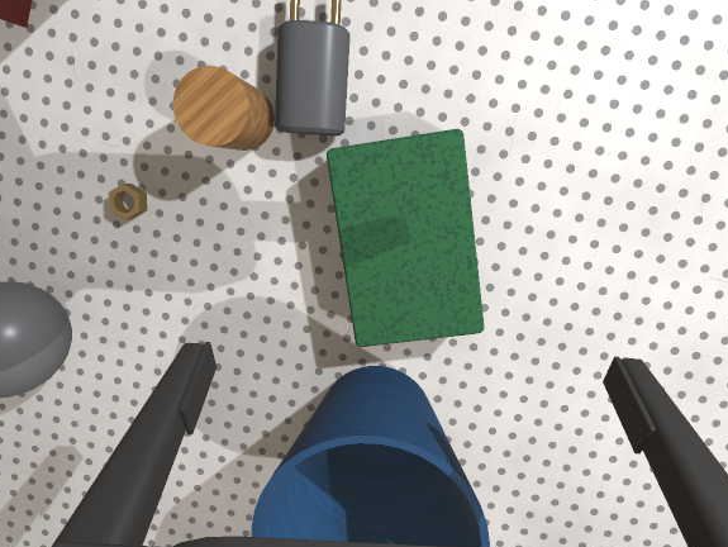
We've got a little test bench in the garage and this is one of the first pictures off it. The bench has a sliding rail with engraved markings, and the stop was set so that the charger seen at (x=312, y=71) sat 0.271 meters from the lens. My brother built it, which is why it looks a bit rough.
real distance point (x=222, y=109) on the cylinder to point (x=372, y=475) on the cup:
0.256 meters.
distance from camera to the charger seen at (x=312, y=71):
0.271 meters.
